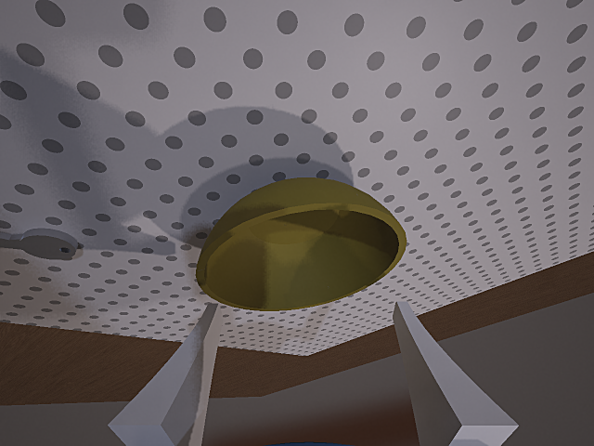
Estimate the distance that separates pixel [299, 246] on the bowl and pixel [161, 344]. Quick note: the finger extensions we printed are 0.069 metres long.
Around 2.596 metres, point to point.
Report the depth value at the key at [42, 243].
0.121 metres from the camera.
